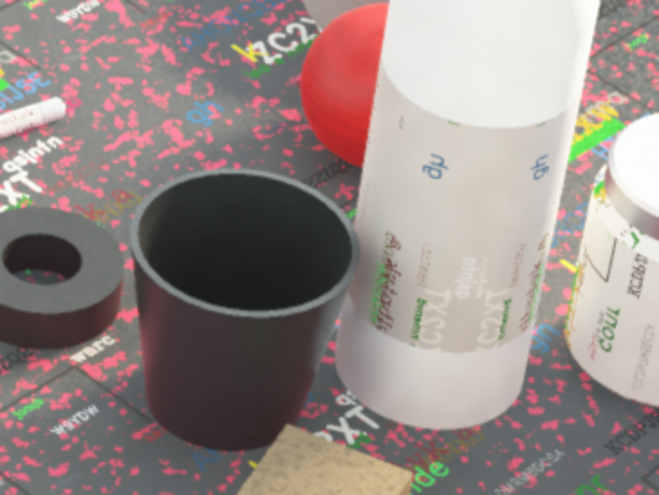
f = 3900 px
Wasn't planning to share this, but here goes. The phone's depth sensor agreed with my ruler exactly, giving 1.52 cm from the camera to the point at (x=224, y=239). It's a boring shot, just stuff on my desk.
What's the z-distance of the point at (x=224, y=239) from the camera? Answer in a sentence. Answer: I think there's been a mix-up: it looks like 1.52 metres, not 1.52 cm.
